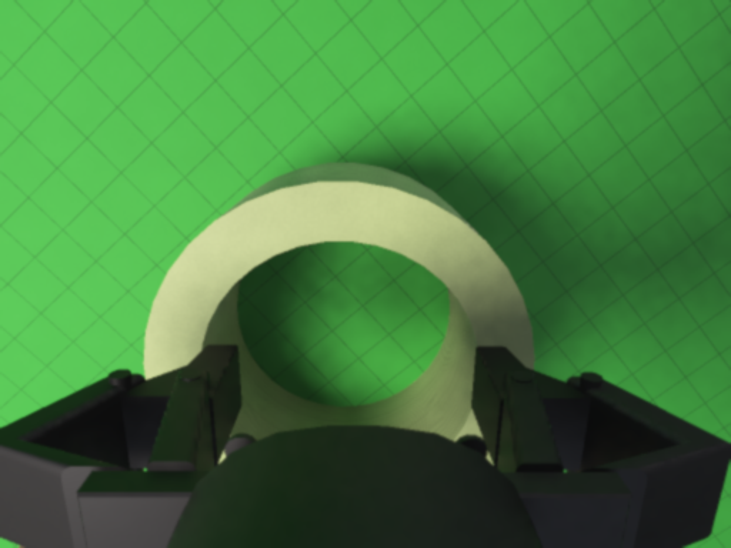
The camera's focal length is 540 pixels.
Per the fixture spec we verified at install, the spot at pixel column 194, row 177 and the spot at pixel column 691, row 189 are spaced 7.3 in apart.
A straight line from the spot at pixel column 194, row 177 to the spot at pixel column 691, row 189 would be 7.3 in long.
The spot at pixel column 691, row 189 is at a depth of 8 in.
